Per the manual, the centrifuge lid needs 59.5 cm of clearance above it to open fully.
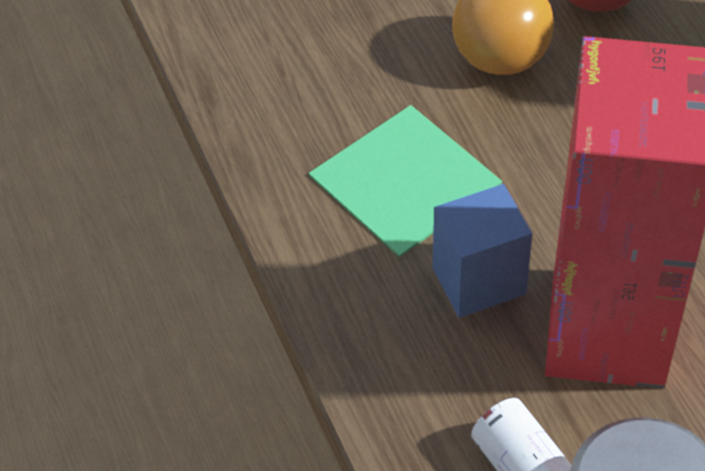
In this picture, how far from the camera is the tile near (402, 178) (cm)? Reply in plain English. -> Around 94.4 cm.
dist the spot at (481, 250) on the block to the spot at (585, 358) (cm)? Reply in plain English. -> I'd say 8.3 cm.
